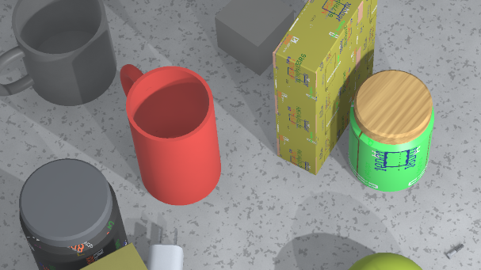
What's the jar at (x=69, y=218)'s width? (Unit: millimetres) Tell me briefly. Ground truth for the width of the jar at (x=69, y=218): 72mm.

For the jar at (x=69, y=218), the width is 72mm.

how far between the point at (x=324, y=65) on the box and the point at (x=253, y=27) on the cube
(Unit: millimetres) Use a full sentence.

Going straight from the point at (x=324, y=65) on the box to the point at (x=253, y=27) on the cube covers 167mm.

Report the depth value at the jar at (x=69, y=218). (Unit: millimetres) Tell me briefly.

Measured from the camera, the jar at (x=69, y=218) is 1116mm away.

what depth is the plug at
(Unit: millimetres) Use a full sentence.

Relative to the camera, the plug sits at a depth of 1204mm.

